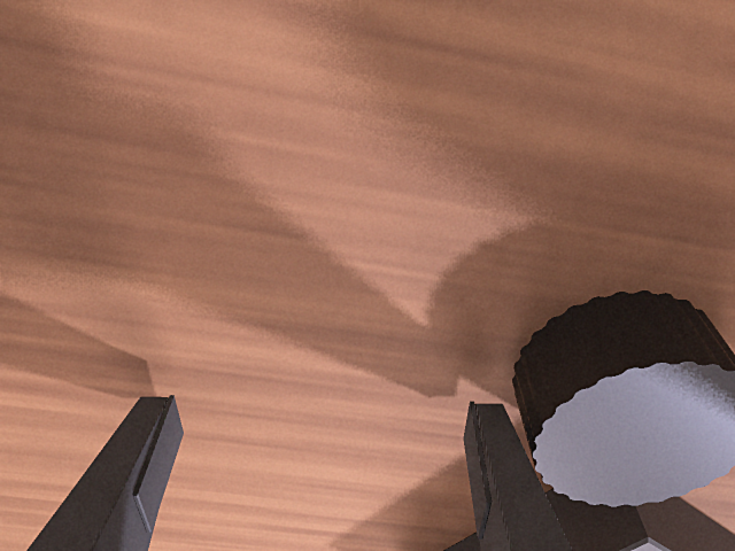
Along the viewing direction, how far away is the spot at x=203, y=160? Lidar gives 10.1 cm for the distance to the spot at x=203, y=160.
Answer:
Depth: 10.1 cm.
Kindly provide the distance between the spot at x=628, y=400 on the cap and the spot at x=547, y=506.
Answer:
Straight line: 2.5 cm.
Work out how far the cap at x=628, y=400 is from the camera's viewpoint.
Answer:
It's 10.8 cm away.
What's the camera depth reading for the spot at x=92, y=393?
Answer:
The depth is 13.5 cm.
